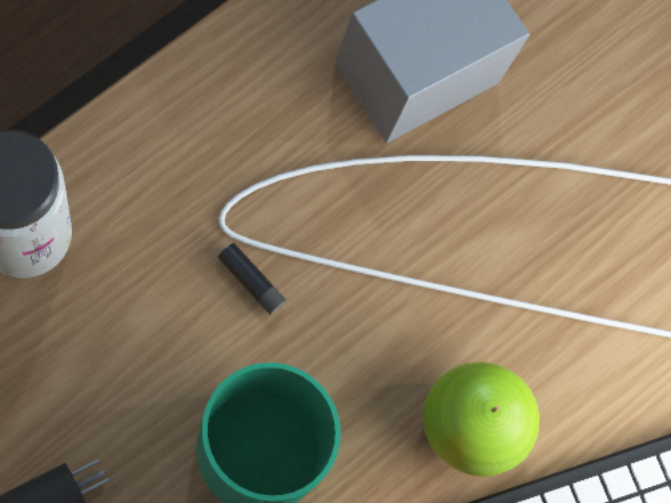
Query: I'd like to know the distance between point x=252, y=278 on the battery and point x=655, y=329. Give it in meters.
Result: 0.257 metres
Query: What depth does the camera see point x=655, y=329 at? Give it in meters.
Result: 0.92 metres
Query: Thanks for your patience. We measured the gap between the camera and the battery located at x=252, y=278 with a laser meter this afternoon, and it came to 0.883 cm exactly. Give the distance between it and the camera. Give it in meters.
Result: It looks closer to 0.883 metres, so I'd double-check that 0.883 cm.
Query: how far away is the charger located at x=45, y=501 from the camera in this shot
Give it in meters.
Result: 0.81 metres
